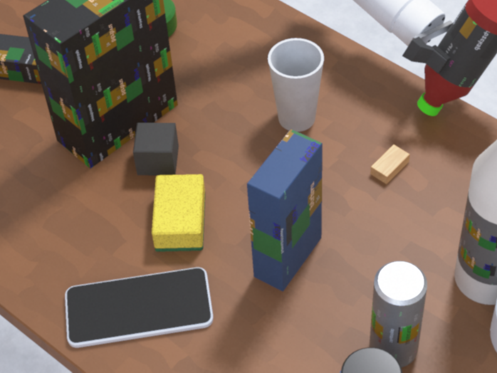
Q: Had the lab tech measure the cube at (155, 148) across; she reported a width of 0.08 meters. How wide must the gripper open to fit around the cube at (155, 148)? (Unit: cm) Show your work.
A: True span = 8.0 cm (from the question)
Answer: 8.0 cm
